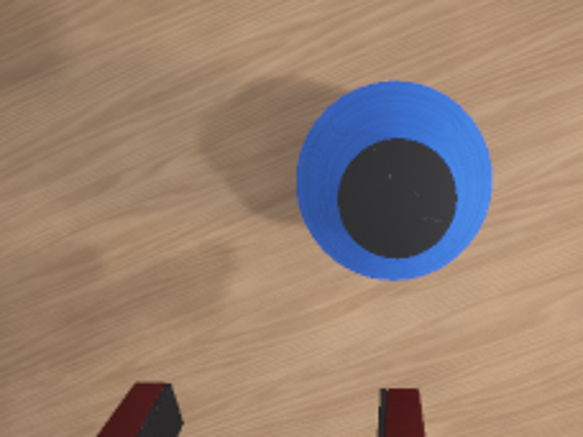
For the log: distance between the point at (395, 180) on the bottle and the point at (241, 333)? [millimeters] 189 mm
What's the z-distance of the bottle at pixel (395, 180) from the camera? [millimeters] 129 mm
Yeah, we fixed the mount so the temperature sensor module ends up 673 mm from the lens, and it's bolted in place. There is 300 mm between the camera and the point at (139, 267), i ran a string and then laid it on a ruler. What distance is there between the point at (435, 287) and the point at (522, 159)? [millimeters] 80 mm
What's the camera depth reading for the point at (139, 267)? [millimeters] 300 mm
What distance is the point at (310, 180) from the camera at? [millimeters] 168 mm
